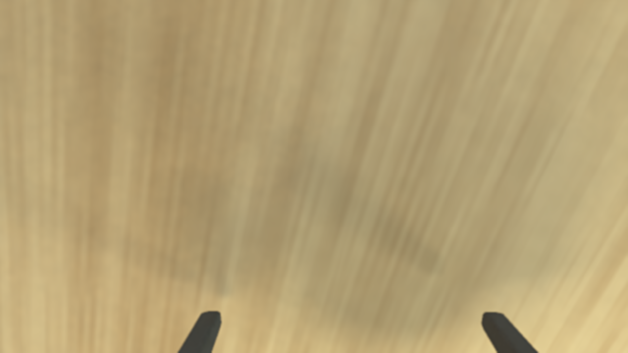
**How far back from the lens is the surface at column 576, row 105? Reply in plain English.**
3.8 inches.

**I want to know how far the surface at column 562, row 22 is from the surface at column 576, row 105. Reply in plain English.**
About 1 inch, straight-line.

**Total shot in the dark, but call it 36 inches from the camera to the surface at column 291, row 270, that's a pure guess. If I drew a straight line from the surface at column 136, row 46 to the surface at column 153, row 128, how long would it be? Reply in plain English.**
0.9 inches or so.

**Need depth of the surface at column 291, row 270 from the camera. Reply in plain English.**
Close to 4.5 inches.

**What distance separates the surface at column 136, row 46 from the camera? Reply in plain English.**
I'd say 3.6 inches.

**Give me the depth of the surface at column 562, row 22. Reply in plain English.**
Depth: 3.5 inches.

